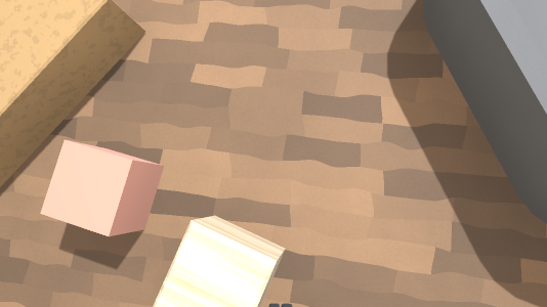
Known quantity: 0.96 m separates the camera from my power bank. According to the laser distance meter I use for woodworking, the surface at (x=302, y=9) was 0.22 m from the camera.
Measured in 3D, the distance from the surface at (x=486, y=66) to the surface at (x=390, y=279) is 0.112 m.
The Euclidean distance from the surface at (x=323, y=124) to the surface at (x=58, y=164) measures 0.136 m.
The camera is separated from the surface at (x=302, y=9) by 0.22 m.
